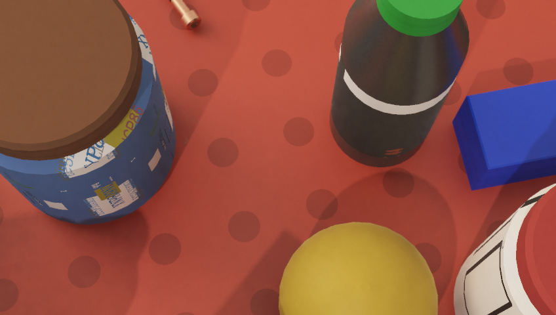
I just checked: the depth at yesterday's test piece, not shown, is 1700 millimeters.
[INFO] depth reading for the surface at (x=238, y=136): 408 millimeters
